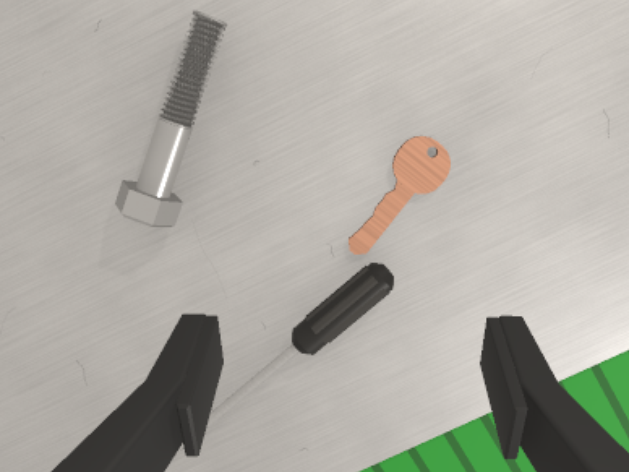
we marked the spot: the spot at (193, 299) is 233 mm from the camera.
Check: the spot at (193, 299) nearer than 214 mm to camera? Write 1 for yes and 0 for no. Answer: 0
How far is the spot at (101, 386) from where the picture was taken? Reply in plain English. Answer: The camera is 240 mm from the spot at (101, 386).
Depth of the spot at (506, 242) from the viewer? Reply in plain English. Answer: Depth: 227 mm.
